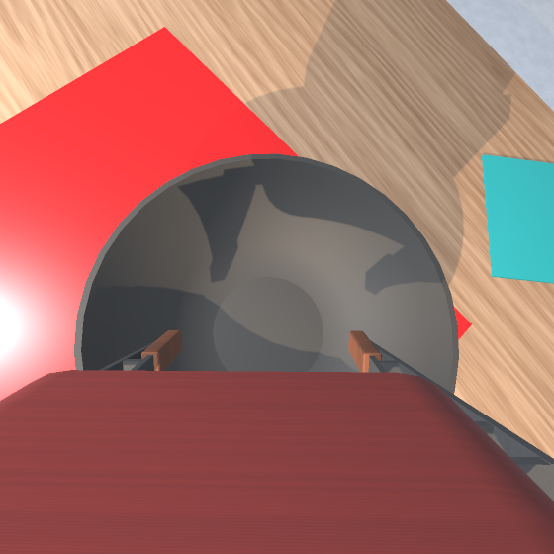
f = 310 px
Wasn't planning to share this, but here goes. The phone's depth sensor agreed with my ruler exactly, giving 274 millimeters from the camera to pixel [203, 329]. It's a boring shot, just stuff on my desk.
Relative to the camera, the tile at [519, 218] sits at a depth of 331 millimeters.
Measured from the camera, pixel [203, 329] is 274 millimeters away.
